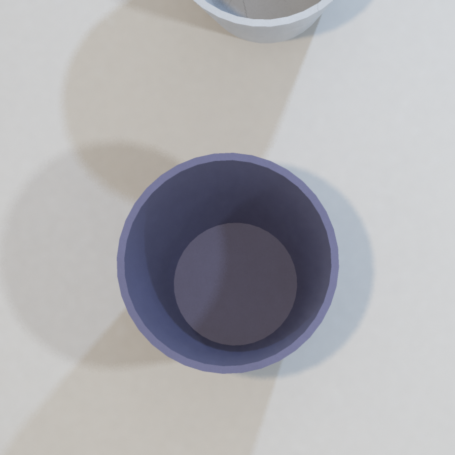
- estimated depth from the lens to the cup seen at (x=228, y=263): 73.5 cm
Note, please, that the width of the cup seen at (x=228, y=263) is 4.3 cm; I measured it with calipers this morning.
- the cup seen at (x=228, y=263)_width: 4.3 cm
